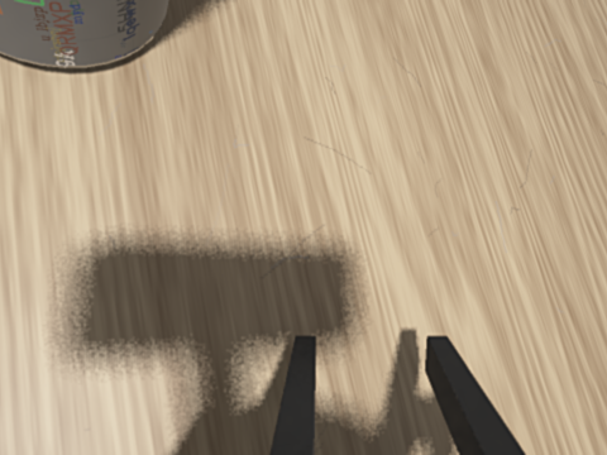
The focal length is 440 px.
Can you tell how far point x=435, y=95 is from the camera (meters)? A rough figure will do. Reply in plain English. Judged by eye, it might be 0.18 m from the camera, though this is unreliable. Estimated at 0.19 m.
